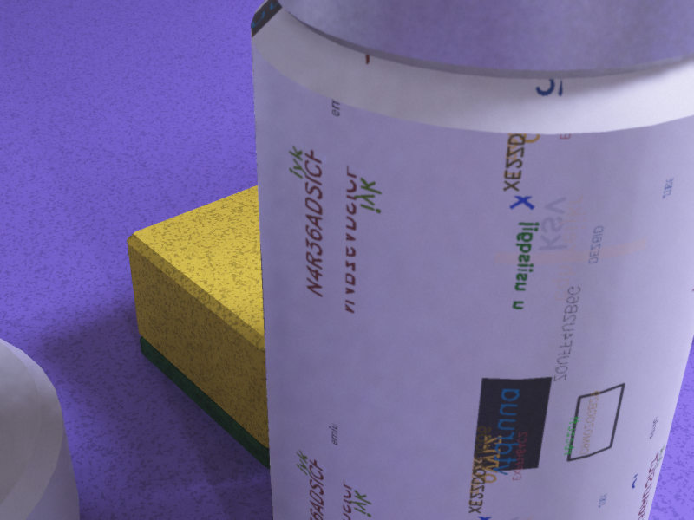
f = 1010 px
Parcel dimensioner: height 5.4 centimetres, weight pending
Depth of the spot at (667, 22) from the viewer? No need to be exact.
12 centimetres
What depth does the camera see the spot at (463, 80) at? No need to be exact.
13 centimetres
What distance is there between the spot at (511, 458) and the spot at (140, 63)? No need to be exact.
36 centimetres
